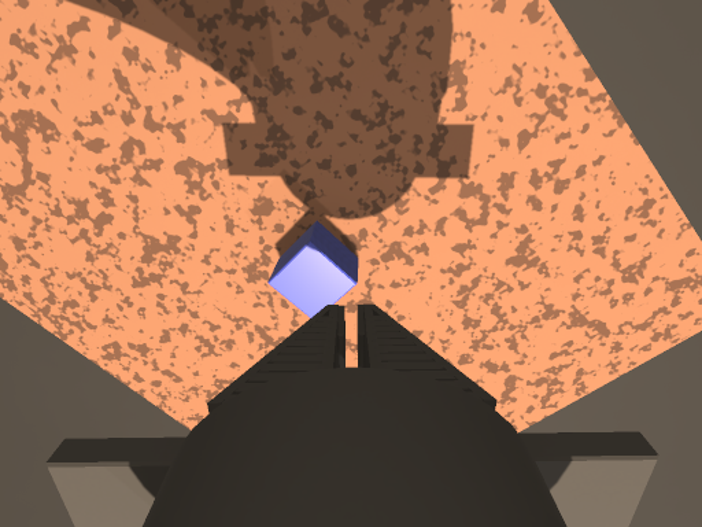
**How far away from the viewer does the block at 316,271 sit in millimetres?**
Estimated at 177 mm.

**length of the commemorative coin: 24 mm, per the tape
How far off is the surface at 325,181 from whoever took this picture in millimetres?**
The camera is 189 mm from the surface at 325,181.

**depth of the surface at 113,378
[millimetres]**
Close to 245 mm.

